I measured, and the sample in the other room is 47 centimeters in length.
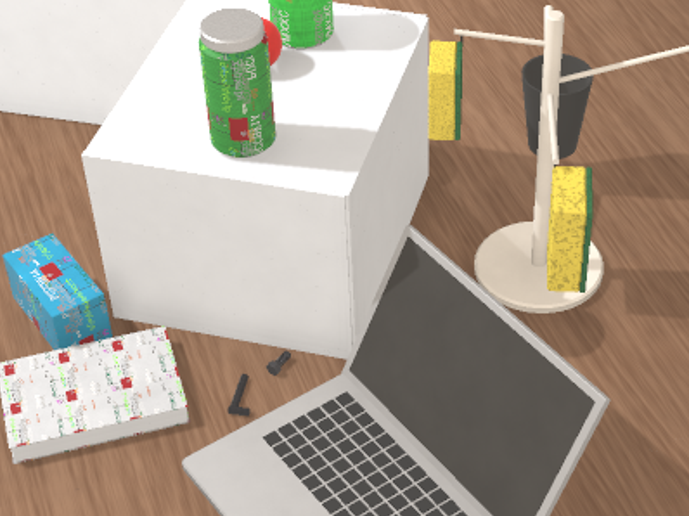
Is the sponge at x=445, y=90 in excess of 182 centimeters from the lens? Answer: nope
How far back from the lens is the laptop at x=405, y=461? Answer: around 159 centimeters
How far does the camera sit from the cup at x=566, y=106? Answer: around 182 centimeters
